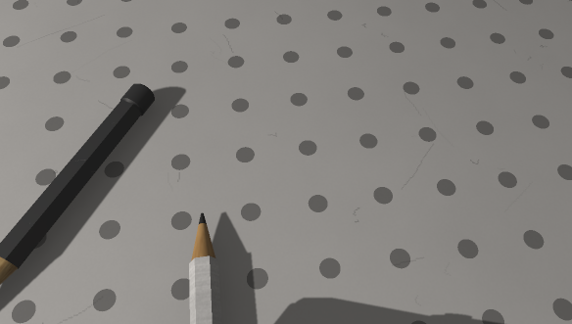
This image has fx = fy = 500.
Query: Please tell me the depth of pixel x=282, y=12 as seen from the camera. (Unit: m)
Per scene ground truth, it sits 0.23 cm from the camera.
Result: 0.23 cm can't be right. It looks like about 0.23 m.
